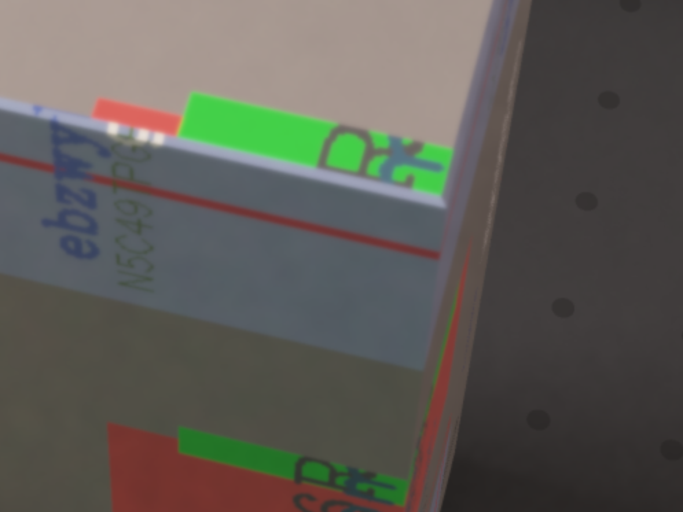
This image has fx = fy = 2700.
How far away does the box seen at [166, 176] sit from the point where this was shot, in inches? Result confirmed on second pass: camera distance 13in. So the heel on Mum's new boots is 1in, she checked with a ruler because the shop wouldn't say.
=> 13
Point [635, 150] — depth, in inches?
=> 23.9
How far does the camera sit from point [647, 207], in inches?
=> 23.5
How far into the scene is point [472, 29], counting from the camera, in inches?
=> 13.2
